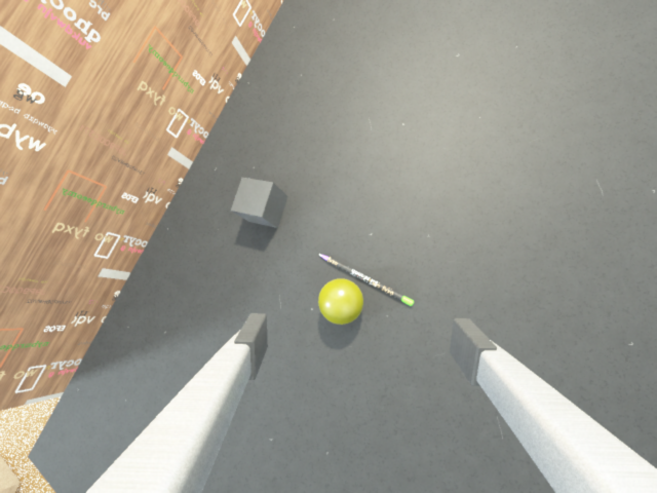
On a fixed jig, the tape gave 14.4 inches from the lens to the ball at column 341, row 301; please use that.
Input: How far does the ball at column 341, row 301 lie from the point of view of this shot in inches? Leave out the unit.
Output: 14.4
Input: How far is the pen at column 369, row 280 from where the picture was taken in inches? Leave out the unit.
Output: 16.4
